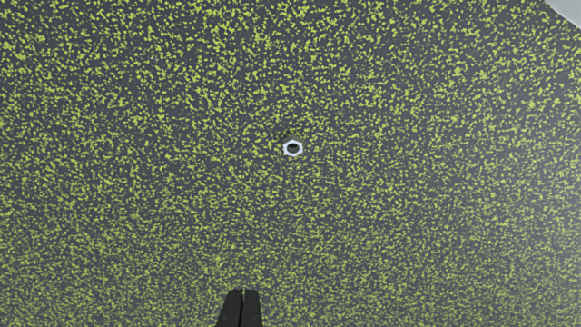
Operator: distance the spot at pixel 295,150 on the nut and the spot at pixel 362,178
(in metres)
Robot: 0.044
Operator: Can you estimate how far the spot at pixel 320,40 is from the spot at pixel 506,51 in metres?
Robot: 0.086
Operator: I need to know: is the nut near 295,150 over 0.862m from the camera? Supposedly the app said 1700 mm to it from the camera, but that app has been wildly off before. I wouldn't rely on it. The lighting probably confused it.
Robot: no
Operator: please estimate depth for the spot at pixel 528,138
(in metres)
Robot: 0.232
